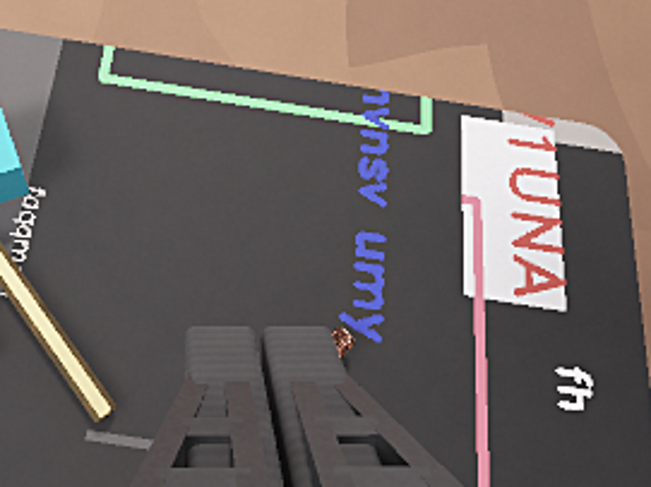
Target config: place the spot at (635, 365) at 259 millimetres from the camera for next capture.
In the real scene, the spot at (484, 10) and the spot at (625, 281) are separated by 116 millimetres, point to point.
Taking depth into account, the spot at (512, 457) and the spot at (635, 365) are 56 millimetres apart.
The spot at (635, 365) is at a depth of 278 millimetres.
